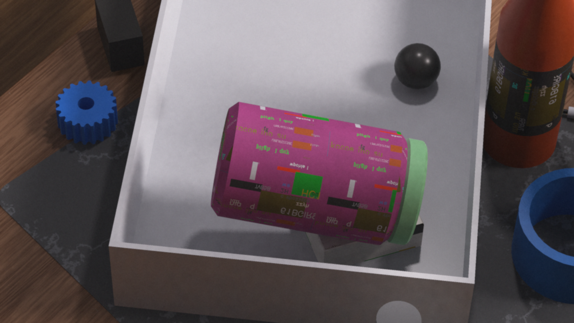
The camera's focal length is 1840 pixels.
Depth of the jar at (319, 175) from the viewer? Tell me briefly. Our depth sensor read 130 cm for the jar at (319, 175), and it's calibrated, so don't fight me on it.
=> The z-distance from the camera to the jar at (319, 175) is 130 cm.
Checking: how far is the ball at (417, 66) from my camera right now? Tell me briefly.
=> In camera coordinates, the ball at (417, 66) has a depth of 147 cm.
